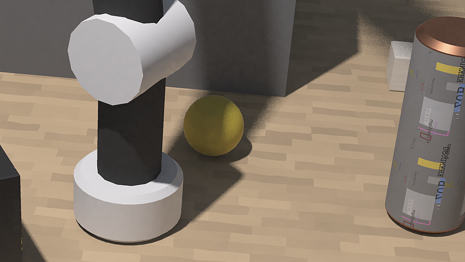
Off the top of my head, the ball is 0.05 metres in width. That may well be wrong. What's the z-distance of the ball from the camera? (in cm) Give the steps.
Real size ≈ 4.2 cm
Edges: (183, 125), (243, 125)
Size in pixels = 243 − 183 = 60 px
Focal length ≈ 1070 px
Distance from the camera = focal length × real size ÷ size in pixels = 1070 × 4.2 ÷ 60 = 74.9 cm
